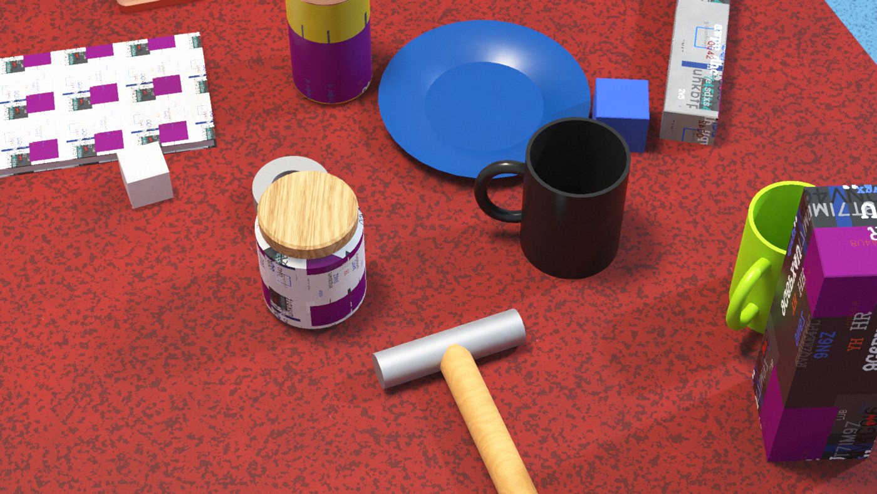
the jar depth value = 121 cm
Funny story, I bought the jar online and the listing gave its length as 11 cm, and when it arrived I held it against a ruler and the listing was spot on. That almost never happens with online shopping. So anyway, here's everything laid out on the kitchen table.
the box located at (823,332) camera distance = 102 cm
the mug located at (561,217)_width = 11 cm
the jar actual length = 11 cm
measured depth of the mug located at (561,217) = 118 cm
